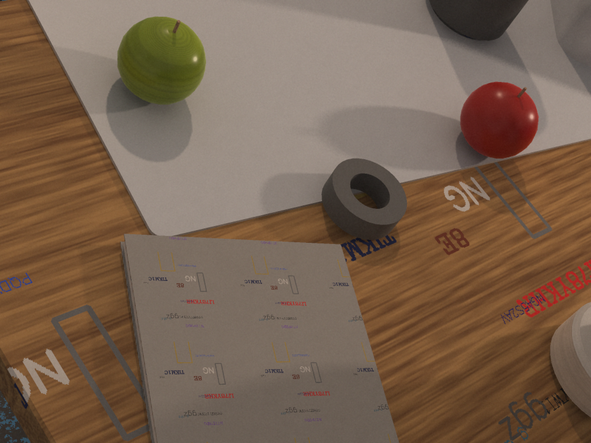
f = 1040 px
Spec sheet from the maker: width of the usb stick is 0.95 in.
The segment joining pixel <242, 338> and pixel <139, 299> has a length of 3 in.
